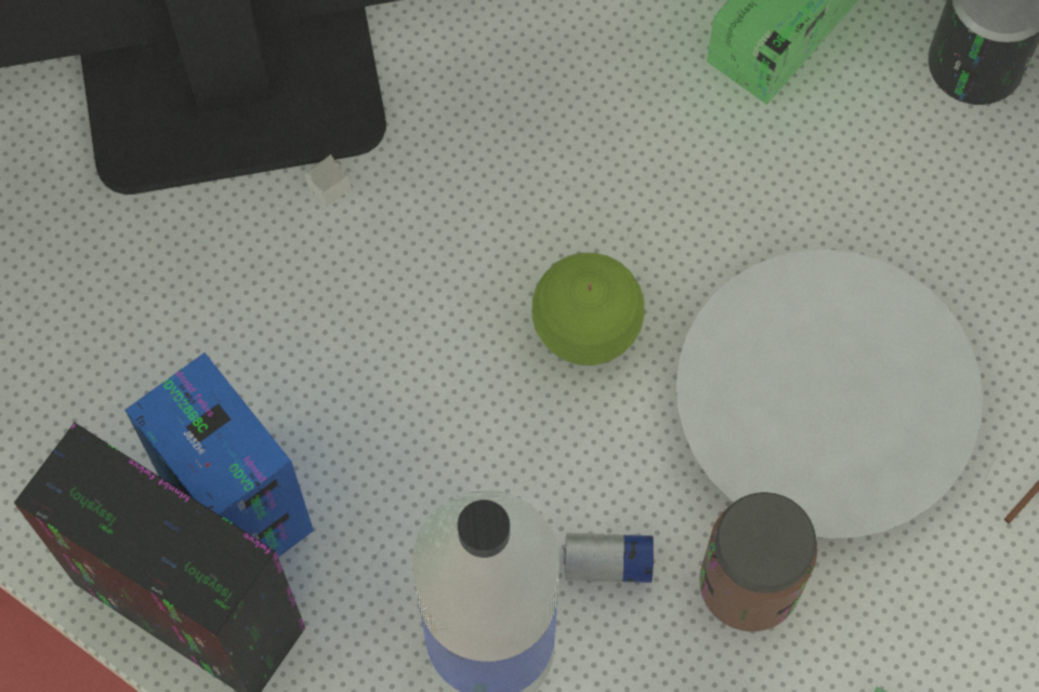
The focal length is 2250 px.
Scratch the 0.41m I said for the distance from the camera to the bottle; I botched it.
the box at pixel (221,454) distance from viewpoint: 1.44m.
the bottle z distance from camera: 1.31m.
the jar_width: 0.07m.
